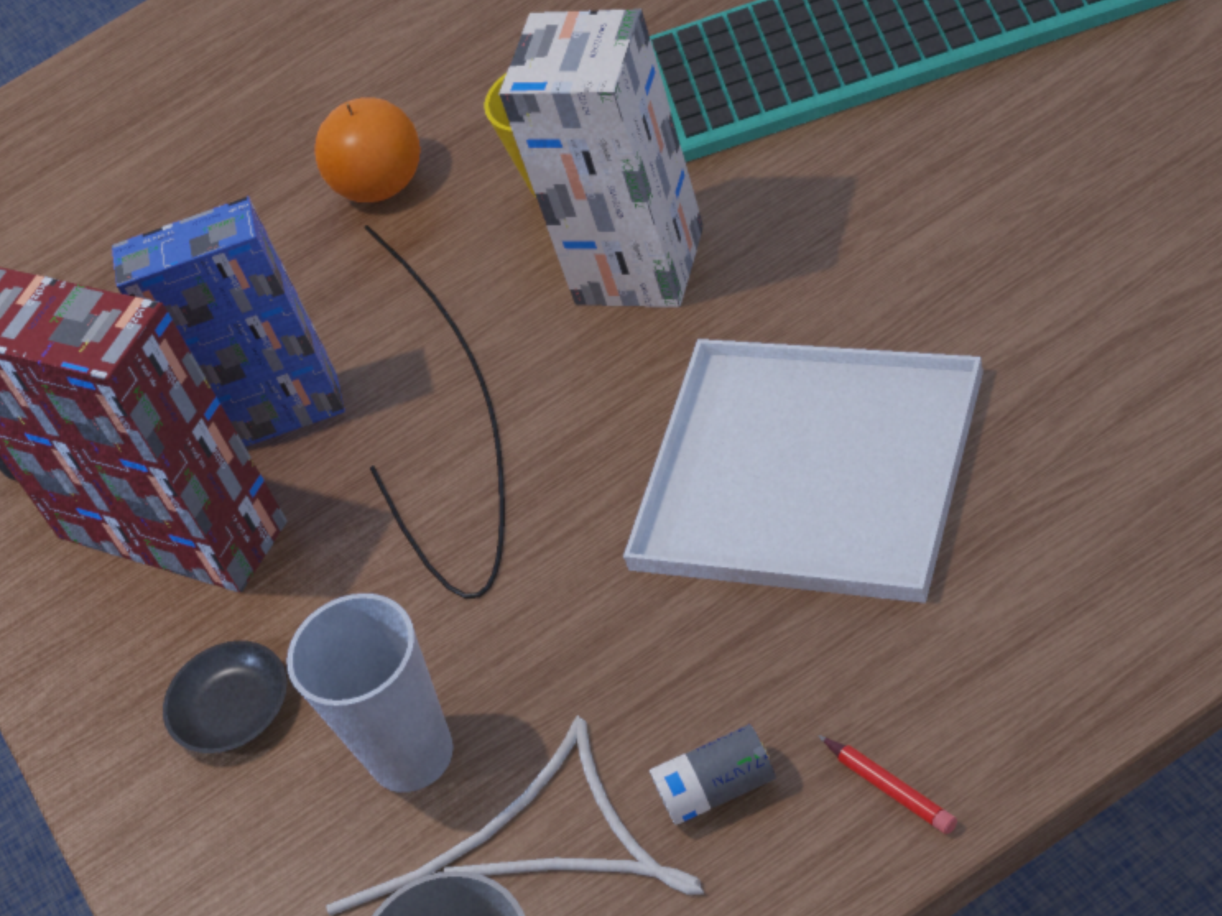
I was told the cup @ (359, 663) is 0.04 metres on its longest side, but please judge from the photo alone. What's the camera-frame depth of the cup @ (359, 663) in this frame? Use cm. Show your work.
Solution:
True span: about 11.9 cm
Edges: (333, 600), (400, 791)
Apparent span = sqrt((400 - 333)^2 + (791 - 600)^2) = 202 px
Focal length: about 2170 px
Distance from the camera = focal length * true span / apparent span = 2170 * 11.9 / 202 = 127.8 cm
